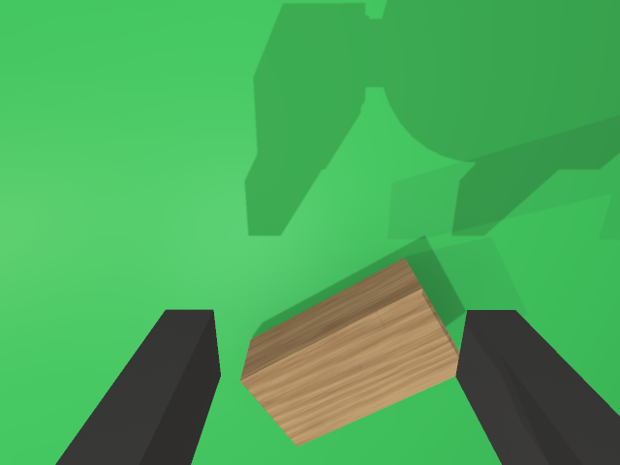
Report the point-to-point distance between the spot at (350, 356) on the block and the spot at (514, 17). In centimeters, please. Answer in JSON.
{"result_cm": 13.8}

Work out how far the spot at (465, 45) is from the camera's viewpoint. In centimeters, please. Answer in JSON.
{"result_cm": 12.7}

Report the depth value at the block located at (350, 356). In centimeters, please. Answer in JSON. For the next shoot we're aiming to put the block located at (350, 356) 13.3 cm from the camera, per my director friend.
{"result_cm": 13.9}

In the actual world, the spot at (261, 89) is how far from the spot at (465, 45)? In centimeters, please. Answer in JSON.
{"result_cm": 7.6}

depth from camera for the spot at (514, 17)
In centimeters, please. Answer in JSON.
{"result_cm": 12.4}

